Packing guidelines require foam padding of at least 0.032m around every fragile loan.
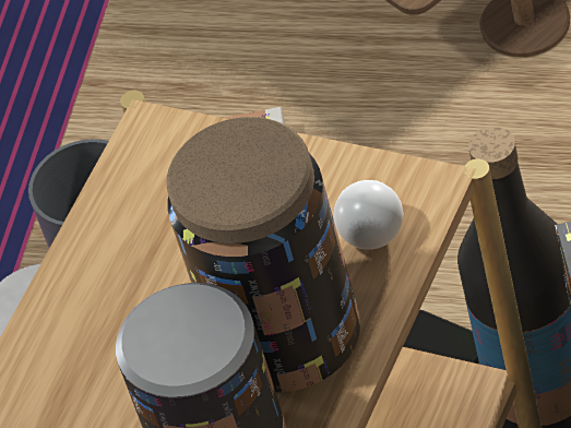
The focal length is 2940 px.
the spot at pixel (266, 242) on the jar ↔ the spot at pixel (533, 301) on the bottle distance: 0.4m.
